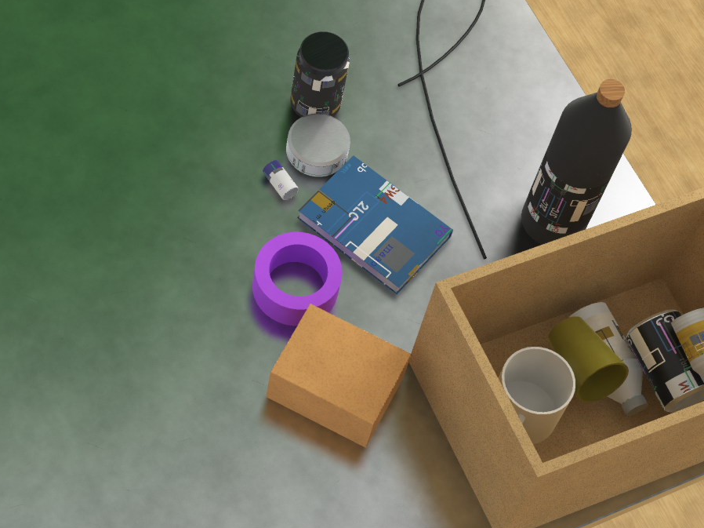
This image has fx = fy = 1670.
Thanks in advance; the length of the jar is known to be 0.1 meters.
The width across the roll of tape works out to 0.1 meters.
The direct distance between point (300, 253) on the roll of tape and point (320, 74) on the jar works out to 0.2 meters.
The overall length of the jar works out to 0.1 meters.
